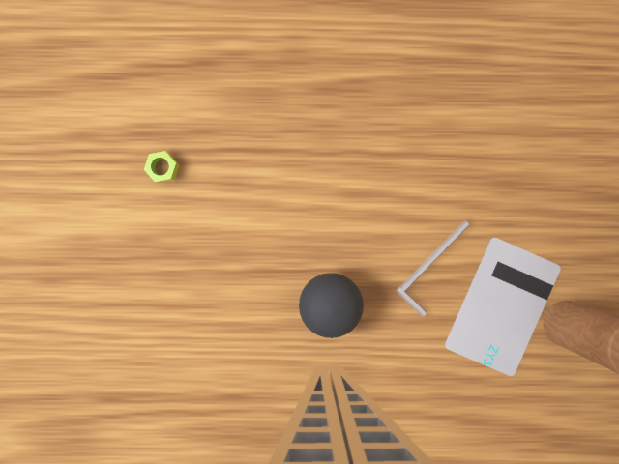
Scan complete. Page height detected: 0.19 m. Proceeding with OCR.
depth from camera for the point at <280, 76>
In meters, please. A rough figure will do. ~0.35 m
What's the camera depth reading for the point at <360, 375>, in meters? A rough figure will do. ~0.36 m
